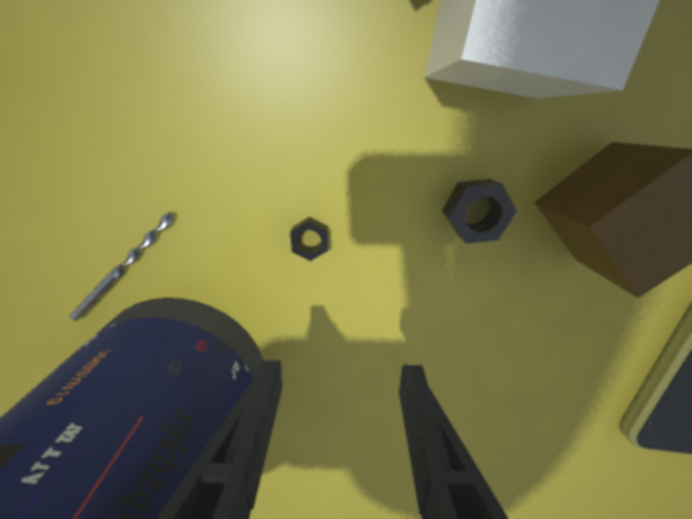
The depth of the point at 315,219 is 5 inches.
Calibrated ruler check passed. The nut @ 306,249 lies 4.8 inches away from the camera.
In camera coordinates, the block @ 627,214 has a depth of 3.6 inches.
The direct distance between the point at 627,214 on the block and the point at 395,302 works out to 2.9 inches.
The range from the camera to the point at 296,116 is 4.3 inches.
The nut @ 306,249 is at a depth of 4.8 inches.
